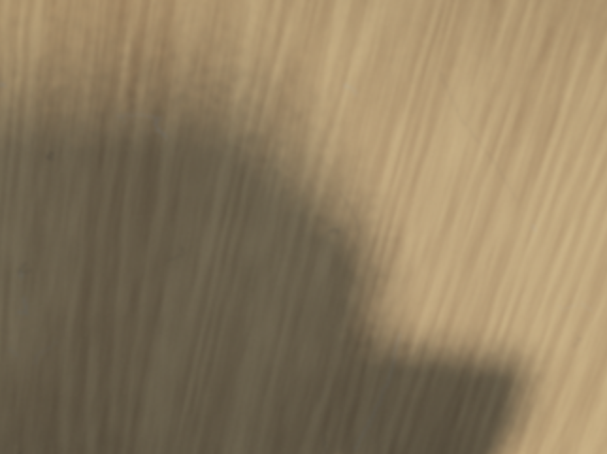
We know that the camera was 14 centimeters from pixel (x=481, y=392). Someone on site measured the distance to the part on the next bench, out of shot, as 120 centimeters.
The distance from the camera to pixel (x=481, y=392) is 14 centimeters.
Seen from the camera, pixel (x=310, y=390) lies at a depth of 14 centimeters.
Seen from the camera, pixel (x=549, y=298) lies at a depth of 13 centimeters.
